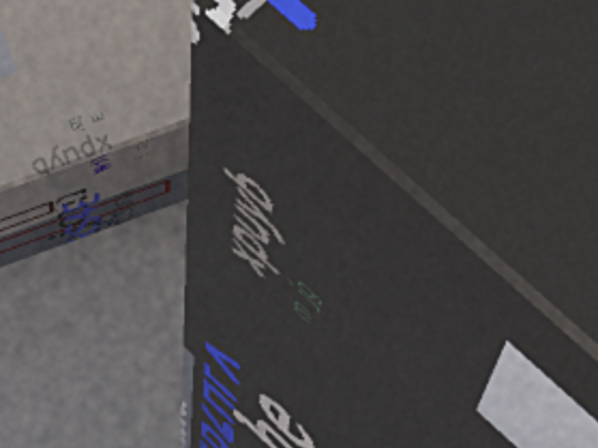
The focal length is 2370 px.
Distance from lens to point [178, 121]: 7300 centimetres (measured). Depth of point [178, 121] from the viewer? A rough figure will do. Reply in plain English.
Roughly 40 centimetres. The 7300 centimetres figure must have the wrong number or unit.
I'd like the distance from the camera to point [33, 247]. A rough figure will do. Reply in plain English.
Somewhere near 43 centimetres.
